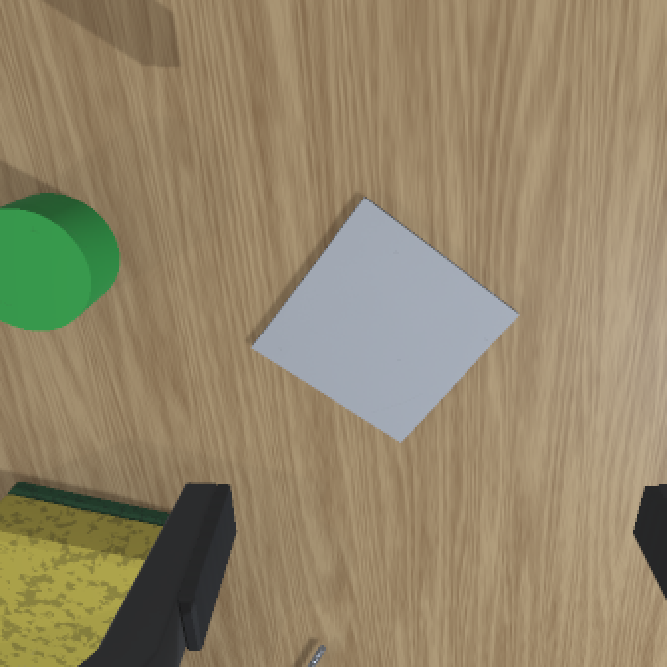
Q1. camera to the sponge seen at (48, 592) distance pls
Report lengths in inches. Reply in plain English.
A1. The range from the camera to the sponge seen at (48, 592) is 8.6 inches.

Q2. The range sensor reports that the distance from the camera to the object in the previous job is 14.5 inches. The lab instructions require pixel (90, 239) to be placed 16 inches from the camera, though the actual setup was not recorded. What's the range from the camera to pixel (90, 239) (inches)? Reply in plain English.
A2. The distance between the lens and pixel (90, 239) is 6.9 inches.

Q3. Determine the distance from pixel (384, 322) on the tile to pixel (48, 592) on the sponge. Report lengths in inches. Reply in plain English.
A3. A string stretched from pixel (384, 322) on the tile to pixel (48, 592) on the sponge would measure 5.8 inches.

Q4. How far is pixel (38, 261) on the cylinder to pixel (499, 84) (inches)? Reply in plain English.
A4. From pixel (38, 261) on the cylinder to pixel (499, 84) it is 5.3 inches.

